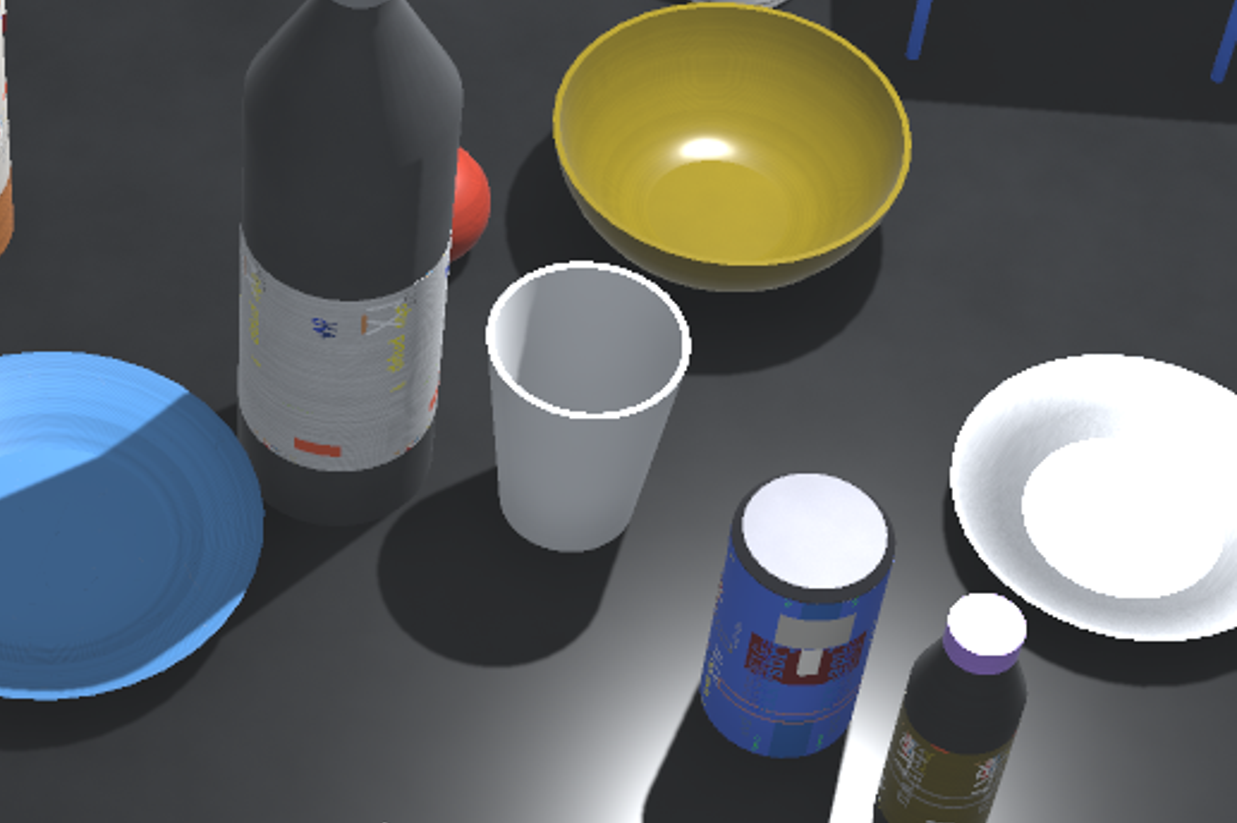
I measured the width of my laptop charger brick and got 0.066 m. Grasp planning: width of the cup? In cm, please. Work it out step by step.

Depth ≈ 152.9 cm
Opposite edges: (495, 413), (674, 399)
Span in the image = √((674 - 495)² + (413 - 399)²) = 180 px
Focal length ≈ 3640 px
True span = depth × span in the image / focal length = 152.9 × 180 / 3640 = 7.6 cm
